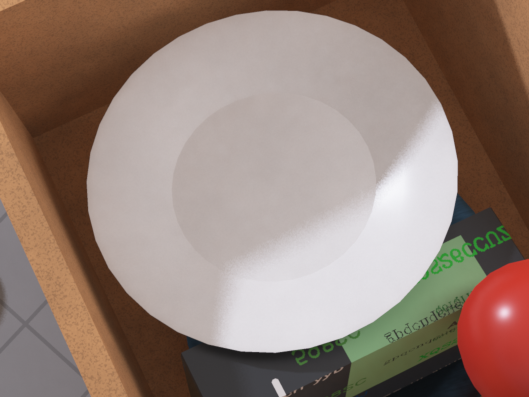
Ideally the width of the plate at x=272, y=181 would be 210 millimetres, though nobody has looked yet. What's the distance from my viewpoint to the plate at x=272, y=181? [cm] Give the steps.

Real size ≈ 17.8 cm
Opposite edges: (86, 181), (457, 181)
Size in pixels = 457 - 86 = 371 px
Focal length ≈ 1120 px
Depth = focal length * real size / size in pixels = 1120 * 17.8 / 371 = 53.7 cm
